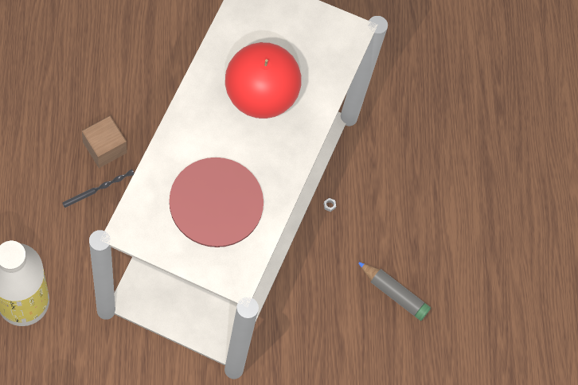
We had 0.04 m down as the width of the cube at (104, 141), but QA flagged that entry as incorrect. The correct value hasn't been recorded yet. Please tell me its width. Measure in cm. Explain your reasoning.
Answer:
Depth ≈ 166.1 cm
Edge pixels: (88, 150), (120, 133)
Apparent size = sqrt((120 - 88)^2 + (150 - 133)^2) = 36 px
Focal length ≈ 1450 px
Real size = depth * apparent size / focal length = 166.1 * 36 / 1450 = 4.1 cm
